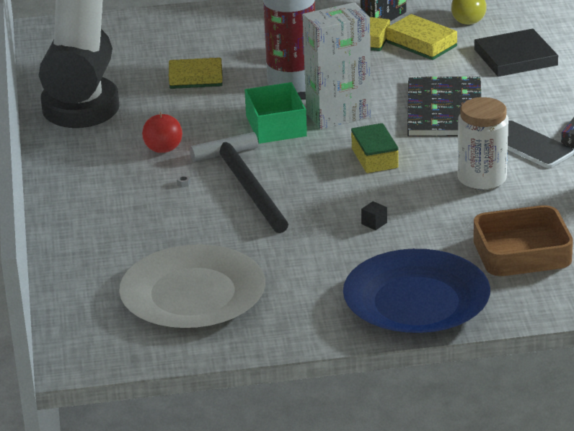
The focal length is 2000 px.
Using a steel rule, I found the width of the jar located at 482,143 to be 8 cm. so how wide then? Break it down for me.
Actual size: about 8.0 cm (given)
So the width is 8.0 cm.
